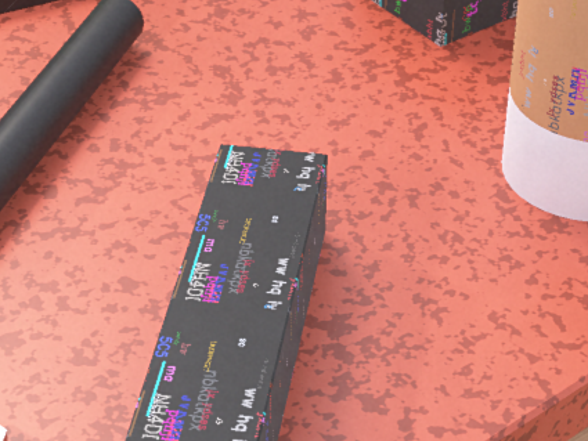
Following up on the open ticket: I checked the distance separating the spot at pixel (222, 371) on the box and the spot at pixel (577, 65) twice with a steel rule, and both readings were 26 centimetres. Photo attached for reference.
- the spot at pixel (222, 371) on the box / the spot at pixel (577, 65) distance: 26 centimetres
